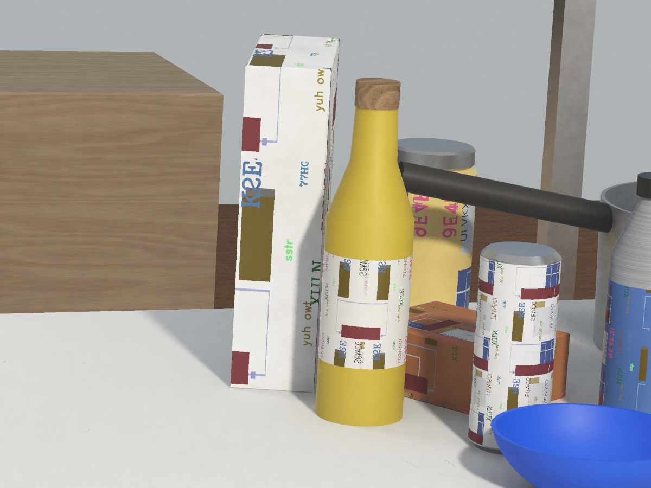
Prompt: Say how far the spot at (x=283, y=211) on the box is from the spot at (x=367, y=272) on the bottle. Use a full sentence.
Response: From the spot at (x=283, y=211) on the box to the spot at (x=367, y=272) on the bottle it is 0.1 meters.

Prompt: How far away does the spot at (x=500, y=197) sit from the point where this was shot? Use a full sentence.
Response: The camera sees the spot at (x=500, y=197) at a depth of 1.92 meters.

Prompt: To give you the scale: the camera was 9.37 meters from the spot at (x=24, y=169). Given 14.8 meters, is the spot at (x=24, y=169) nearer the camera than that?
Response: yes

